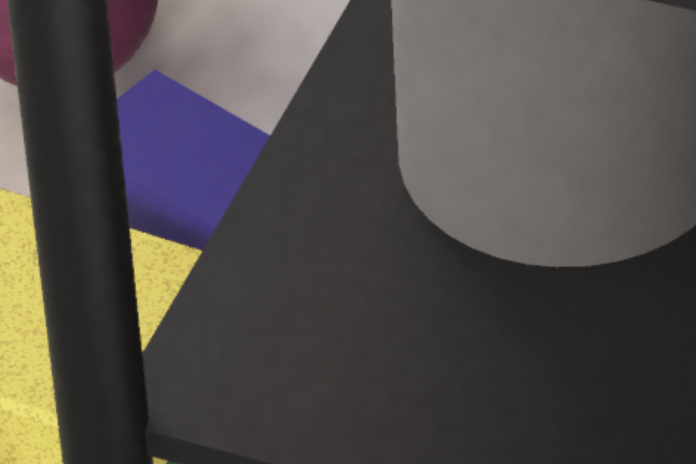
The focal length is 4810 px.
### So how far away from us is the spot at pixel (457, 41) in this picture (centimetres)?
roughly 97.2 cm

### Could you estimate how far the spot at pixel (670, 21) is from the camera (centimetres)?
roughly 96.6 cm

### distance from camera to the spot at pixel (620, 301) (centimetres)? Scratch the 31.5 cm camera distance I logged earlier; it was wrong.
roughly 99.8 cm

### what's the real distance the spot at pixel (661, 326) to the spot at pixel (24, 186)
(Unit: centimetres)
roughly 31.4 cm

